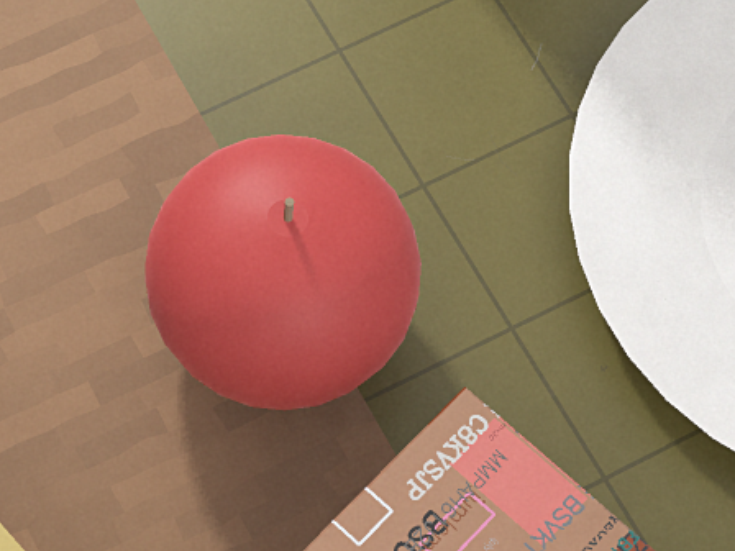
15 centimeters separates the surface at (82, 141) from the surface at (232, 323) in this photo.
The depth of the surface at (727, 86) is 96.2 centimeters.
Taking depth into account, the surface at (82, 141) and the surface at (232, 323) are 15 centimeters apart.
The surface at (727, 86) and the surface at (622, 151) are 5.8 centimeters apart.
